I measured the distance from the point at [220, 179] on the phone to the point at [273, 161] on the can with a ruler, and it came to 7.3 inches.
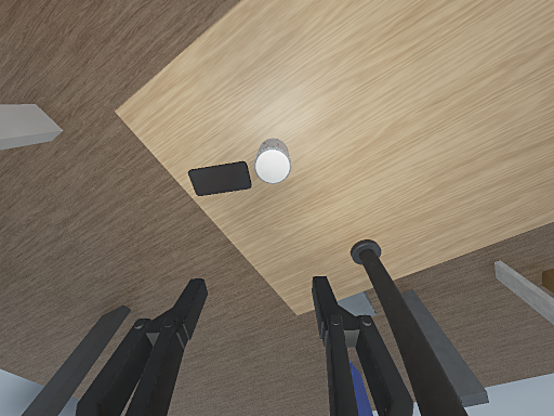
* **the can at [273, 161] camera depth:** 15 inches
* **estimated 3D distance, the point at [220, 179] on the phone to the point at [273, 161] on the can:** 7.3 inches
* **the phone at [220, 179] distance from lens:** 19.9 inches
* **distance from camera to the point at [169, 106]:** 17 inches
